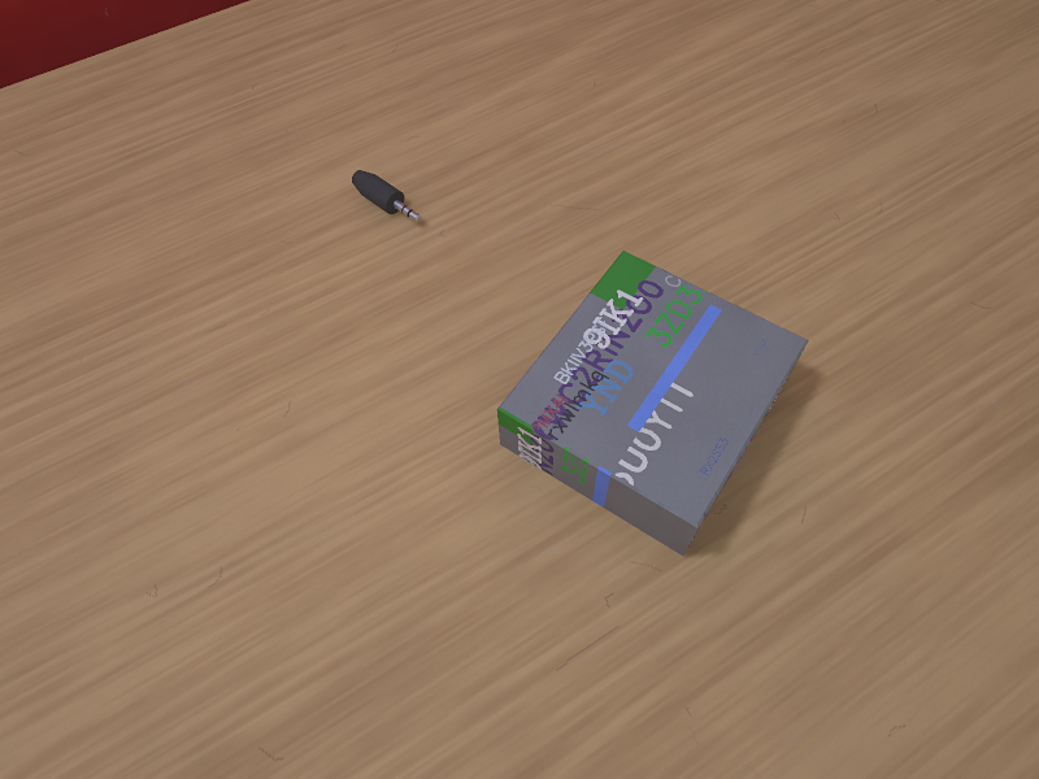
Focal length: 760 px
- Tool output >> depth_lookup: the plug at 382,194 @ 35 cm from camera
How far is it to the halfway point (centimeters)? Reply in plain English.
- That would be 17.5 cm.
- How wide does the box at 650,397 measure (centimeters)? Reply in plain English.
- 7.9 cm
